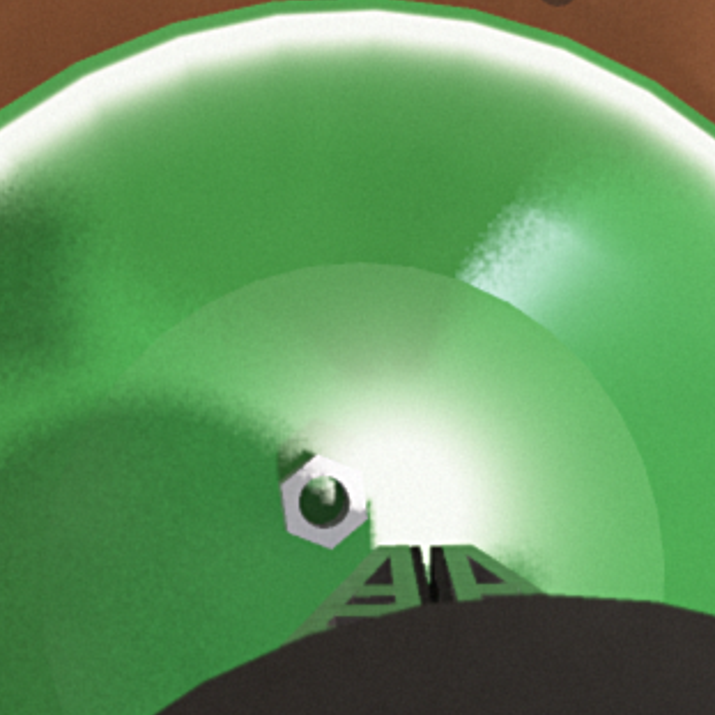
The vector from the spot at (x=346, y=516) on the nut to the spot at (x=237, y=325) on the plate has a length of 3.6 cm.
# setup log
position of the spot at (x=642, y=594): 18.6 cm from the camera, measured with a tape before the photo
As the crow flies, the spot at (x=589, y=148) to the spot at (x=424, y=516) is 6.7 cm.
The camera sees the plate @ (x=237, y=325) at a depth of 17.7 cm.
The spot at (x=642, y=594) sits 18.6 cm from the camera.
